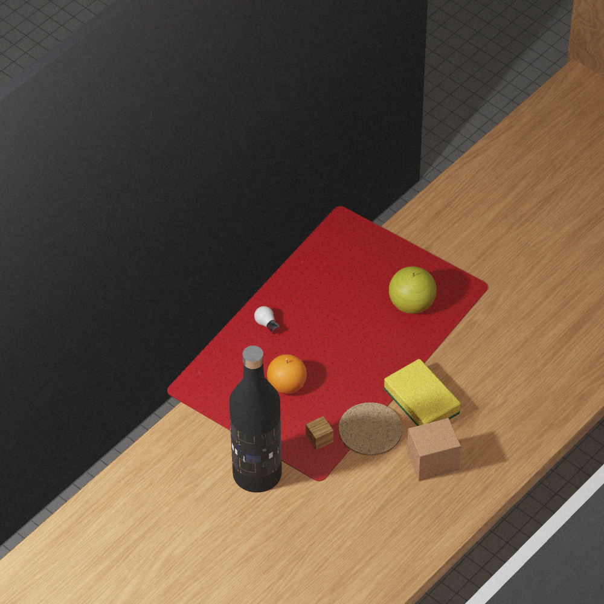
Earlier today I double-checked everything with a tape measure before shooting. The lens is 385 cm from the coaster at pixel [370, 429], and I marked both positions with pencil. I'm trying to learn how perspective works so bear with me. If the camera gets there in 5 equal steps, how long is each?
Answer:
77 cm
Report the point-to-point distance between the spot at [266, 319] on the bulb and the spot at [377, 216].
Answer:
99 cm
